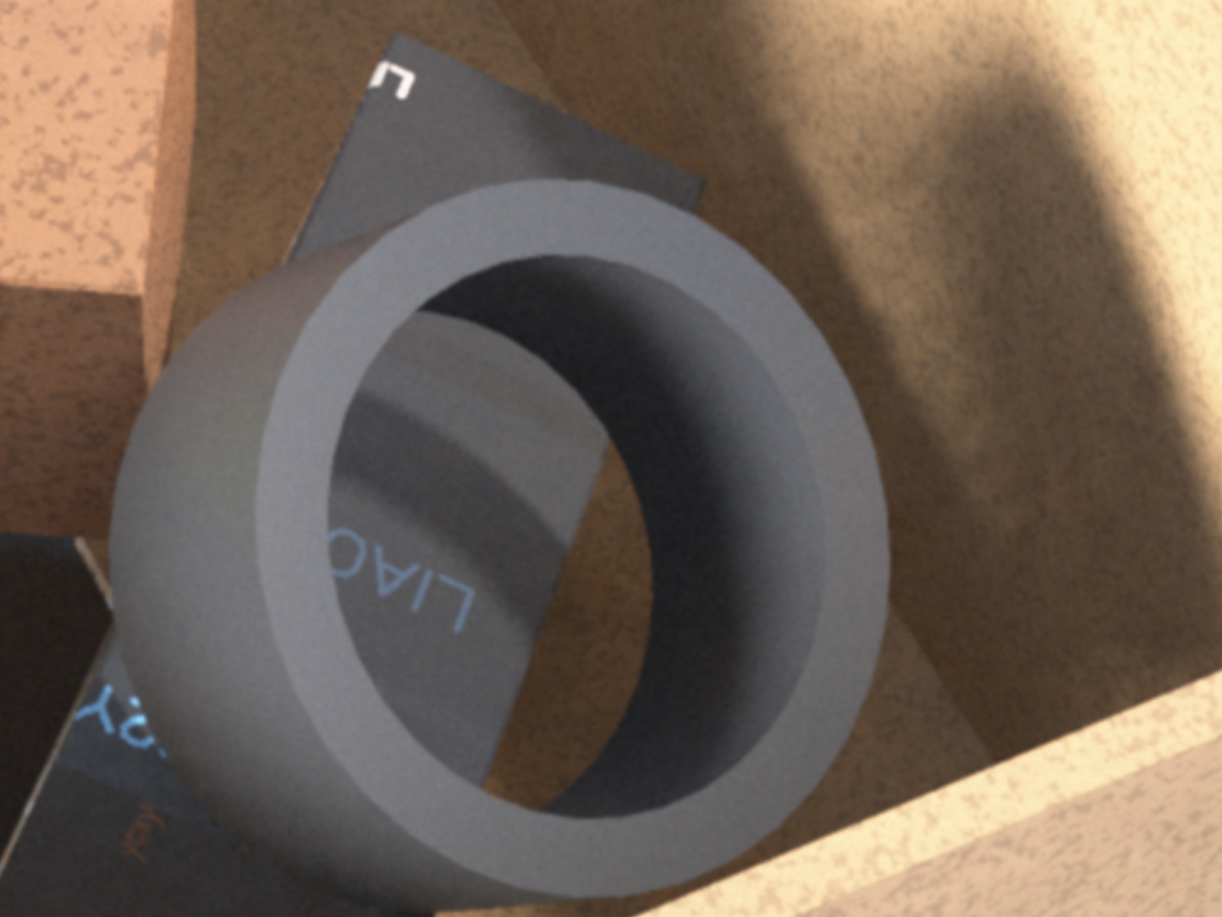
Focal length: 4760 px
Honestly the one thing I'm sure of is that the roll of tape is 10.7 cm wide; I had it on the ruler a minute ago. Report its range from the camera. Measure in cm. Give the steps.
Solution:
True size ≈ 10.7 cm, as given
Edge pixels: (140, 701), (865, 428)
Size in the image = √((865 − 140)² + (701 − 428)²) = 775 px
Distance = focal length × true size / size in the image = 4760 × 10.7 / 775 = 65.7 cm
